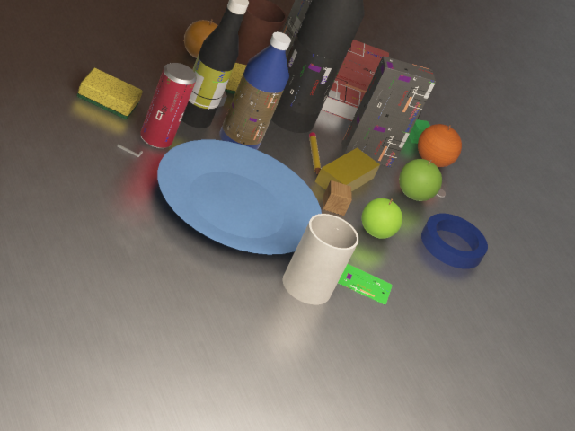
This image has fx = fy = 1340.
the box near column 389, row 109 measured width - 0.1 m
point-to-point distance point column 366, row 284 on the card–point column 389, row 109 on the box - 0.35 m
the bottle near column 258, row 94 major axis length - 0.2 m
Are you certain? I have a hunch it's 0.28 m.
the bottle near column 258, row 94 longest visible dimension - 0.2 m
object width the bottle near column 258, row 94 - 0.07 m
